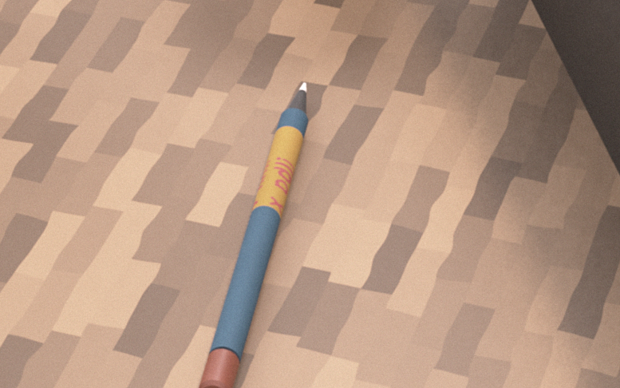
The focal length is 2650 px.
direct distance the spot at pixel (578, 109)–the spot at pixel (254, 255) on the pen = 12.7 centimeters
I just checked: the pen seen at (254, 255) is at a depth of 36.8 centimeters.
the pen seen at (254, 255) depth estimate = 36.8 centimeters
